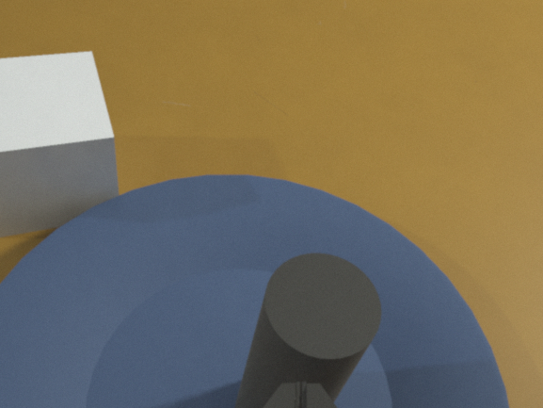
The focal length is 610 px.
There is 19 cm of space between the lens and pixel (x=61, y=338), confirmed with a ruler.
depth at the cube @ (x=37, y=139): 19 cm
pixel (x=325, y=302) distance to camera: 14 cm
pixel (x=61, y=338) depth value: 19 cm
